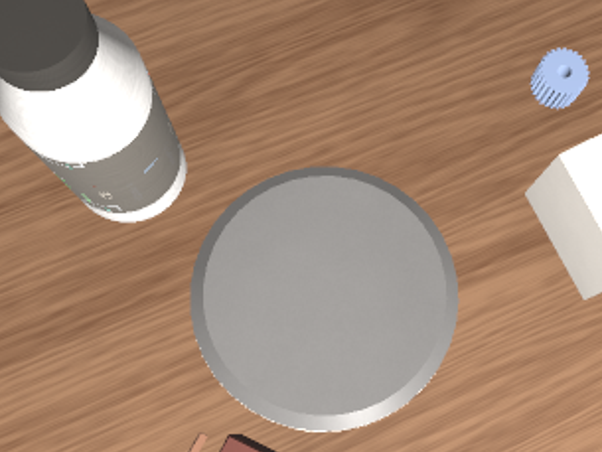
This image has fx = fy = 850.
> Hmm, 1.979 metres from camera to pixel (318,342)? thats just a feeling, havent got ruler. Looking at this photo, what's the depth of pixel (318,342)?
Around 0.229 metres.
